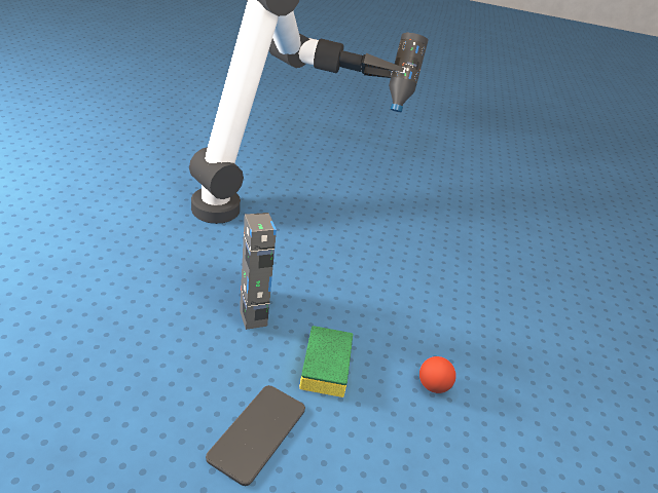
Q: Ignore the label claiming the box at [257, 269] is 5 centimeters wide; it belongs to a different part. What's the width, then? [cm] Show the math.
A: Distance from the camera ≈ 84.8 cm
Edges: (241, 270), (271, 271)
Size in pixels = √((271 - 241)² + (271 - 270)²) = 30 px
Focal length ≈ 540 px
True size = distance from the camera · size in pixels / focal length = 84.8 · 30 / 540 = 4.7 cm
